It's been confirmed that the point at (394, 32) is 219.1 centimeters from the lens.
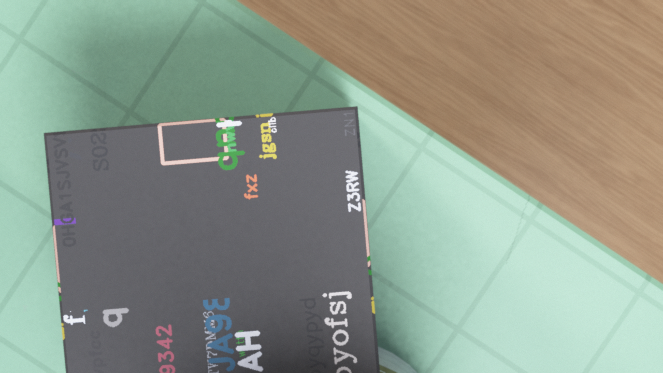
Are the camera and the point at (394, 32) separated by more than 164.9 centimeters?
Yep.
